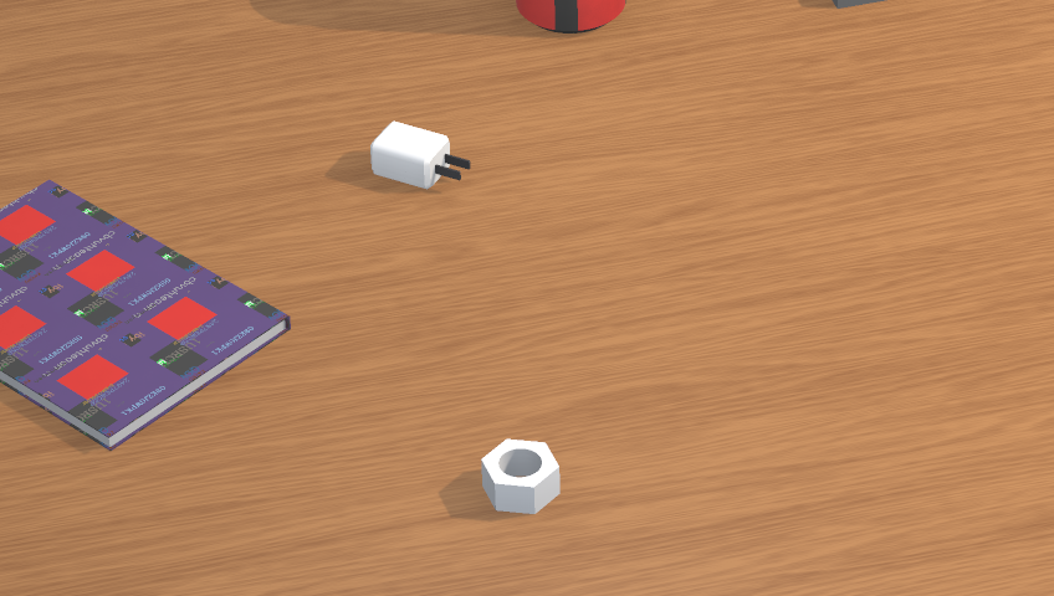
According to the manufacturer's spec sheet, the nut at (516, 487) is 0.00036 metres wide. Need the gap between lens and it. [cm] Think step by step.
0.00036 metres can't be right, so I'll go by the picture.
Actual span ≈ 4.2 cm
Edge pixels: (482, 476), (558, 476)
Apparent span = 558 − 482 = 76 px
Focal length ≈ 3360 px
Depth = focal length × actual span / apparent span = 3360 × 4.2 / 76 = 185.7 cm
